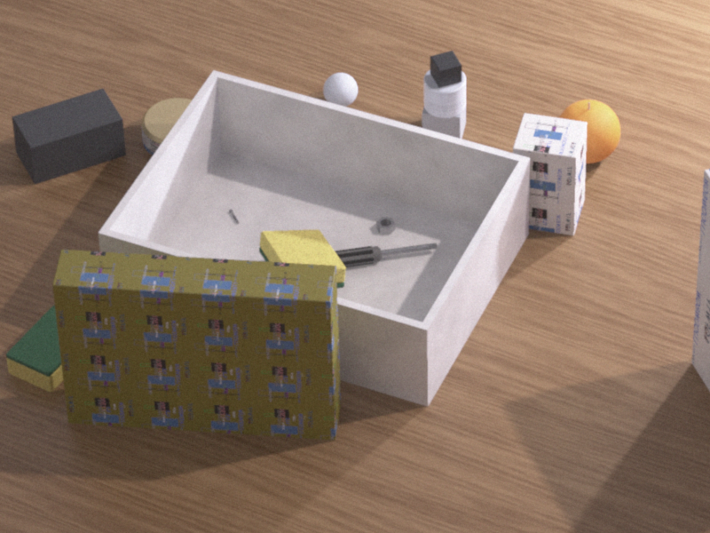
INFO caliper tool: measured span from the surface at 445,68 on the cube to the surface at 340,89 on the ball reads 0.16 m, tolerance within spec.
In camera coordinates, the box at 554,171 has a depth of 3.99 m.
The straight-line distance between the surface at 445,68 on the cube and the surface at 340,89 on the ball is 0.16 m.
